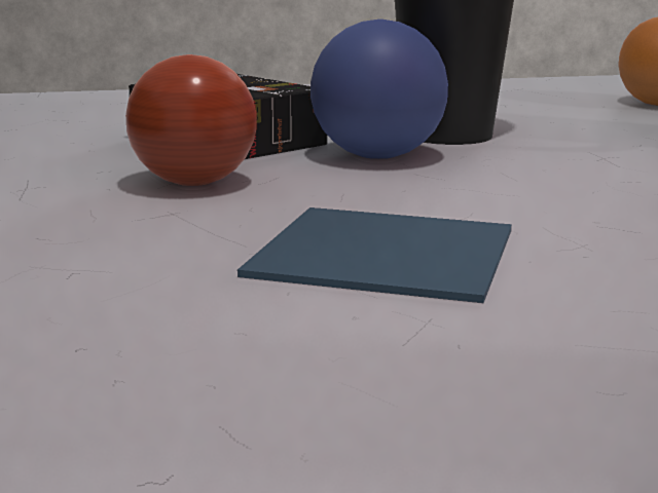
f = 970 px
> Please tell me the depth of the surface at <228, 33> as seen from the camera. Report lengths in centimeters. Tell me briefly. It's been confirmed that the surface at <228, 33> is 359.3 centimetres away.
According to the information above, 359.3 centimetres.
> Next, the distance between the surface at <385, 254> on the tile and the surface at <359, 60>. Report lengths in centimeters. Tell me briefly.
17.1 centimetres
